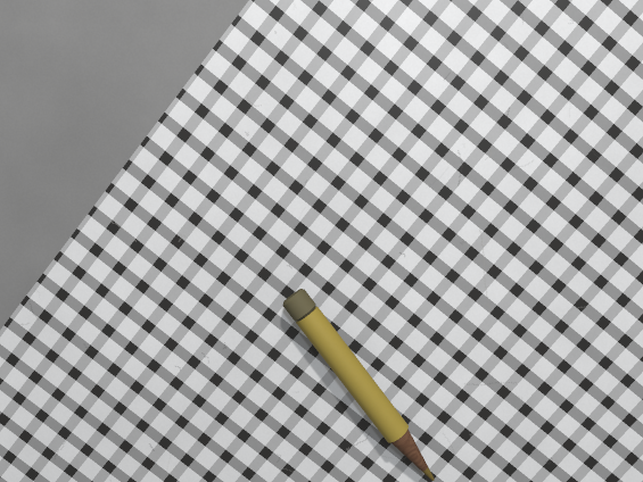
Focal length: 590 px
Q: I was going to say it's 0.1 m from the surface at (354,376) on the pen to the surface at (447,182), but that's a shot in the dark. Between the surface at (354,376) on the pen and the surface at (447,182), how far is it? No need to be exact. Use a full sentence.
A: As the crow flies, the surface at (354,376) on the pen to the surface at (447,182) is 0.08 m.
